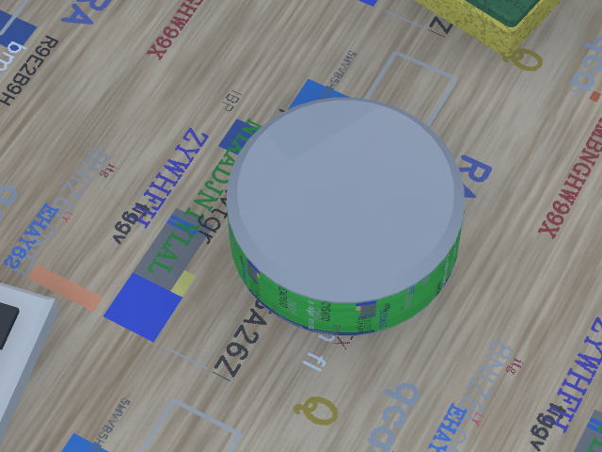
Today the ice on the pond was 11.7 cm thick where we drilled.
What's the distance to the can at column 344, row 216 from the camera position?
57.3 cm
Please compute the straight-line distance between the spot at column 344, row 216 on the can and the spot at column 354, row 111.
4.4 cm
